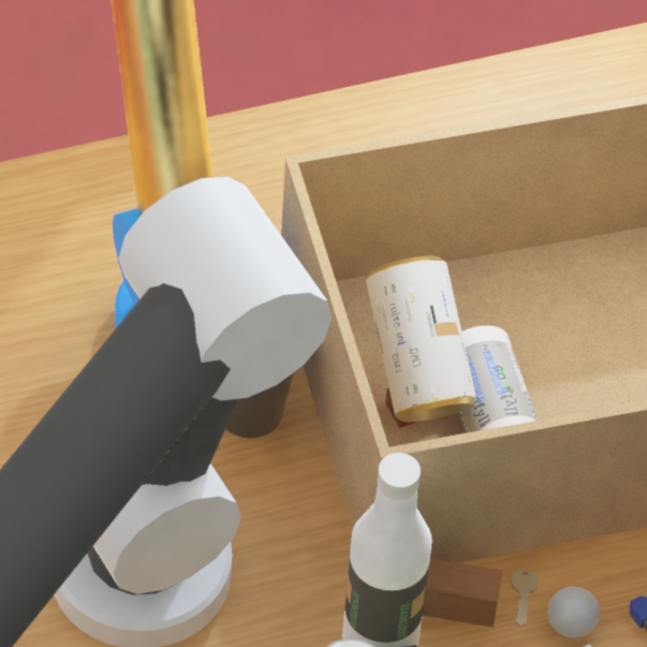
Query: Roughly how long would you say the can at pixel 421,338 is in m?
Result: 0.13
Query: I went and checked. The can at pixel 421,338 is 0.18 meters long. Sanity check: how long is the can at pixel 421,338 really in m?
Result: 0.18
